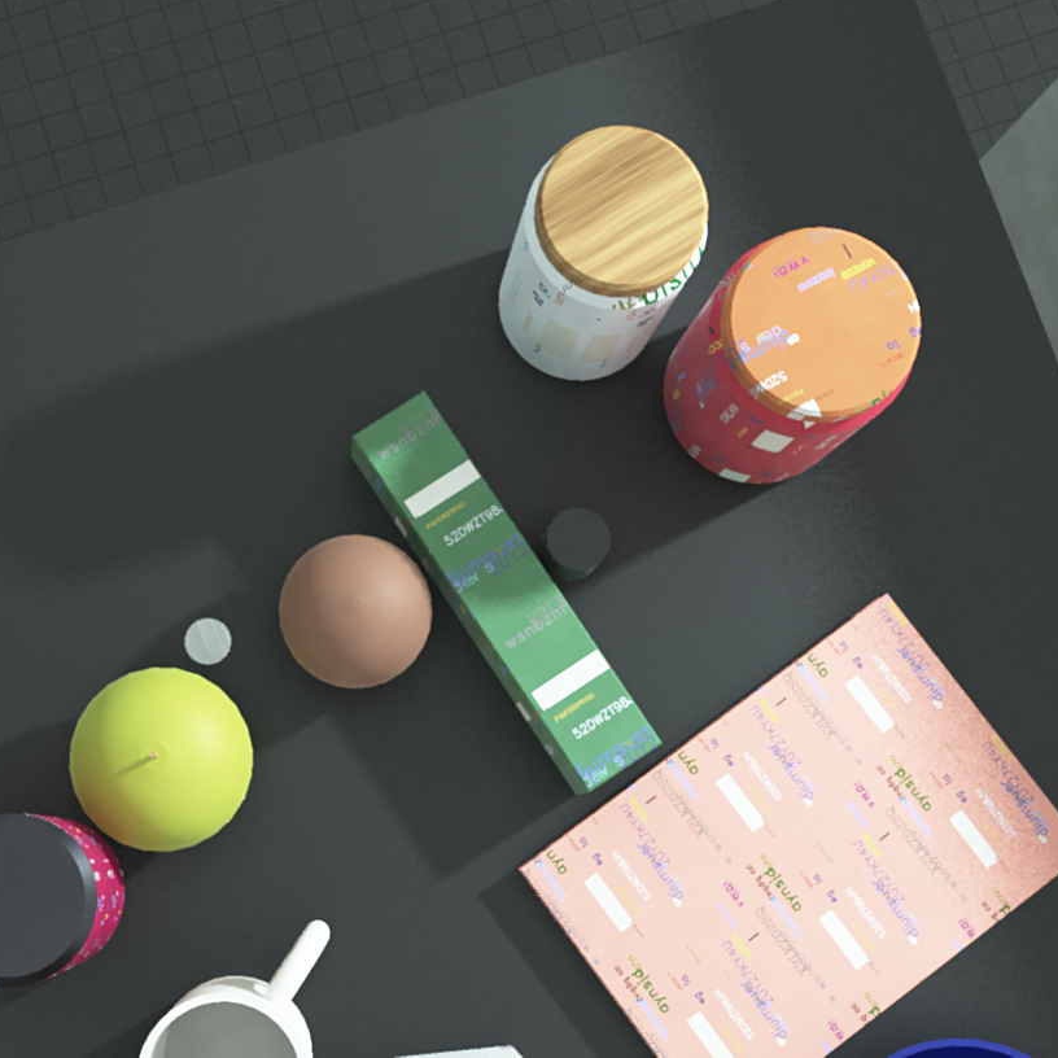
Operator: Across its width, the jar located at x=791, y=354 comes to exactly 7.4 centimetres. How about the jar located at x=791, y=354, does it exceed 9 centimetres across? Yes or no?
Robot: no
